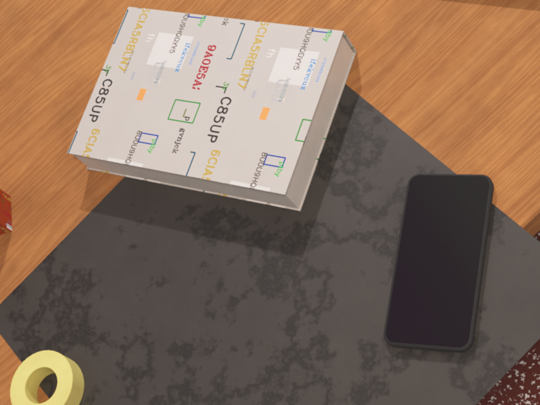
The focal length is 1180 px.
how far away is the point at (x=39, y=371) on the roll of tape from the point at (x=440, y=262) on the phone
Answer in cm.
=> 35.7 centimetres
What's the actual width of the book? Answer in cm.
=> 15.8 centimetres
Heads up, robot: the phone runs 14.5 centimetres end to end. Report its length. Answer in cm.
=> 14.5 centimetres
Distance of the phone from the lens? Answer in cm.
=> 91.9 centimetres
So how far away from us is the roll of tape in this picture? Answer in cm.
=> 101.6 centimetres
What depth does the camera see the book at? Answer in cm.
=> 102.8 centimetres
